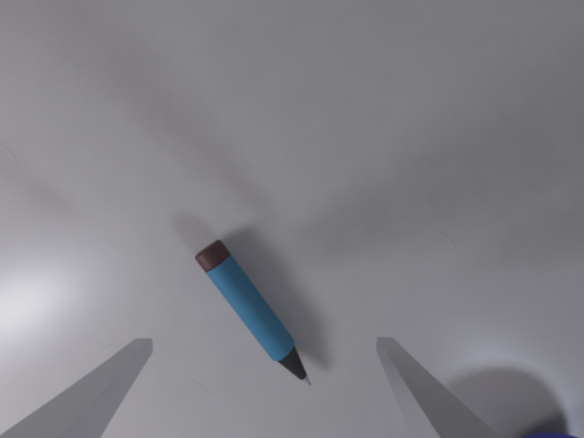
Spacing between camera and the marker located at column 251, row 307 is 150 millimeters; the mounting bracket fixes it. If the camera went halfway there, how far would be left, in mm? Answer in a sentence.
It works out to 75 millimeters.
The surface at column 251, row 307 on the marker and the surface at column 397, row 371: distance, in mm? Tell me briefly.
77 millimeters
